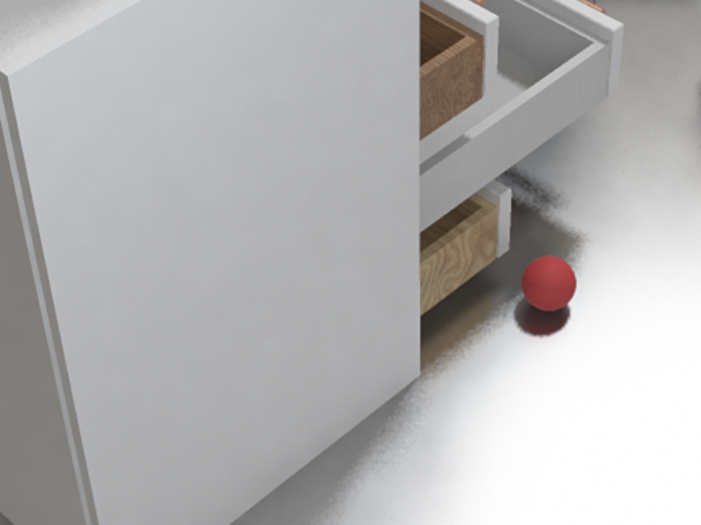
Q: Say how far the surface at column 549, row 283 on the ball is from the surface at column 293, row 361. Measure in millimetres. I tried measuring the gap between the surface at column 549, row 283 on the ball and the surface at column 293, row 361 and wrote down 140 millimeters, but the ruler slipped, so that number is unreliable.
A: ~236 millimeters
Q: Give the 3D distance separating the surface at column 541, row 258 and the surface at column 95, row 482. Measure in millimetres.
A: ~405 millimeters
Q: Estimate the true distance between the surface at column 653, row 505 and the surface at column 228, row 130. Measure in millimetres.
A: ~411 millimeters
